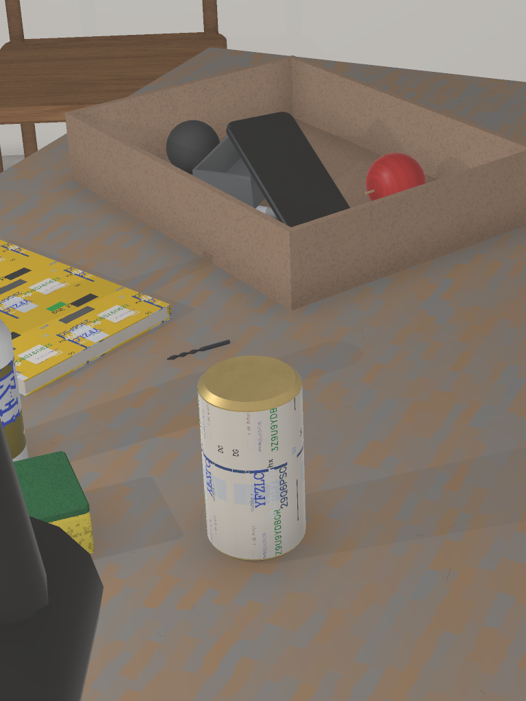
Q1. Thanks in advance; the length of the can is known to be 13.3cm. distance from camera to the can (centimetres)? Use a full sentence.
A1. The distance from the camera to the can is 86.1cm.

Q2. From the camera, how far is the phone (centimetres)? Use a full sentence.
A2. Seen from the camera, the phone lies at a depth of 134.6cm.

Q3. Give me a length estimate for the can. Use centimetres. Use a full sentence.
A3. The overall length of the can works out to 13.3cm.

